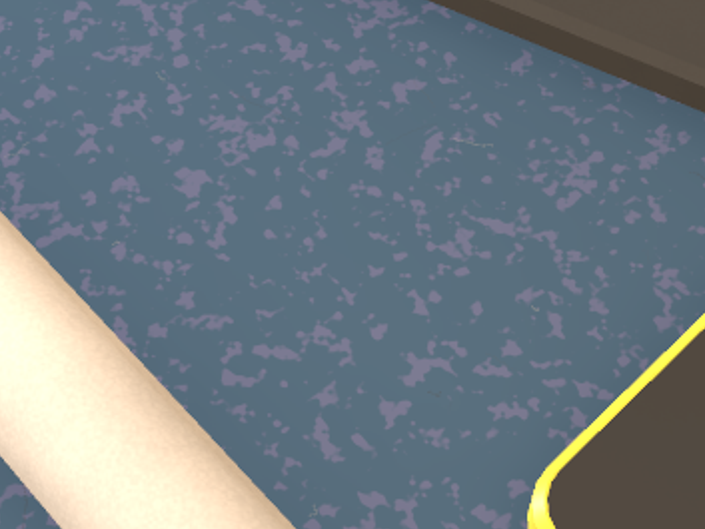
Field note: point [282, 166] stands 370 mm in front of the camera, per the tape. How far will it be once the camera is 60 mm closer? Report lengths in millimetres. 310
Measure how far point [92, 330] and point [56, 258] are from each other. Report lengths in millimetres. 52
